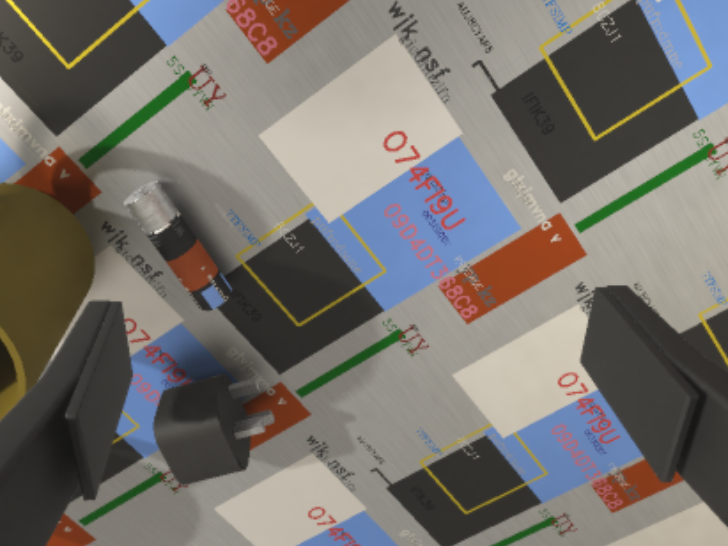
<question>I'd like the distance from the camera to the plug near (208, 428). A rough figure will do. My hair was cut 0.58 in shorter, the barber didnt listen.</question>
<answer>Roughly 12 in.</answer>
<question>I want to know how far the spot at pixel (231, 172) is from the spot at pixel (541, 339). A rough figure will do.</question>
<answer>Roughly 7 in.</answer>
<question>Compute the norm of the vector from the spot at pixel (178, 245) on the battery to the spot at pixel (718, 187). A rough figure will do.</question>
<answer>Roughly 10 in.</answer>
